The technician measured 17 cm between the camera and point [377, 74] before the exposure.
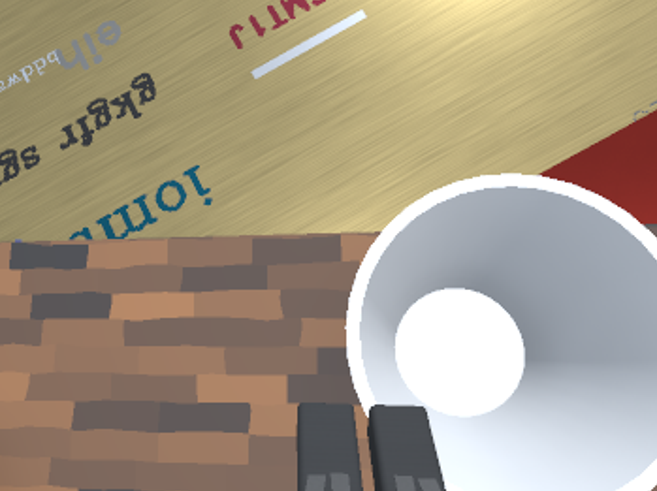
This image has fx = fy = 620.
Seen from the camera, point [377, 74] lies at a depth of 17 cm.
